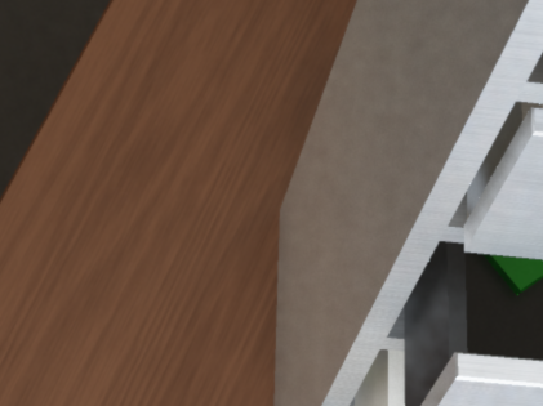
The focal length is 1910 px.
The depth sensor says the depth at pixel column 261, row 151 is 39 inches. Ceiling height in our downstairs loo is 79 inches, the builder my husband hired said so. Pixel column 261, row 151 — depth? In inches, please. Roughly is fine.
39 inches

